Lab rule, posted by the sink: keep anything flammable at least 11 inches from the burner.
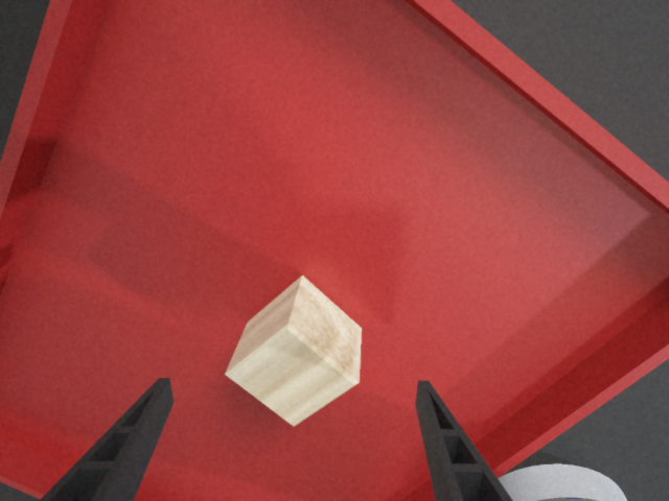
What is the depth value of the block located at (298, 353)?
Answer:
5.1 inches.
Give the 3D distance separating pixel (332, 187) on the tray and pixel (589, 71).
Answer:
3 inches.
